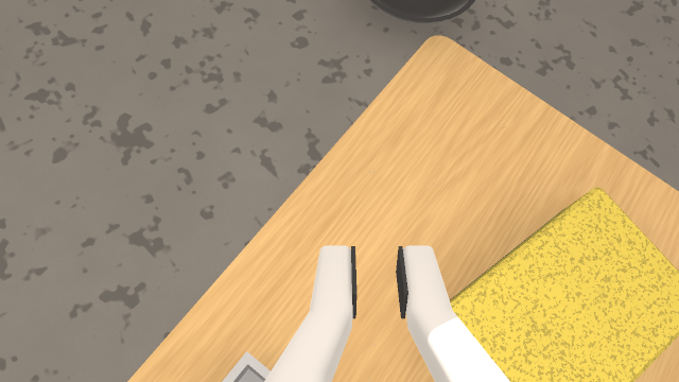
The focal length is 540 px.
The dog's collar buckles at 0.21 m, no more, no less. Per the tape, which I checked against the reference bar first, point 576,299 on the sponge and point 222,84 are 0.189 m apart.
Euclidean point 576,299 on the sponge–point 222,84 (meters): 0.189
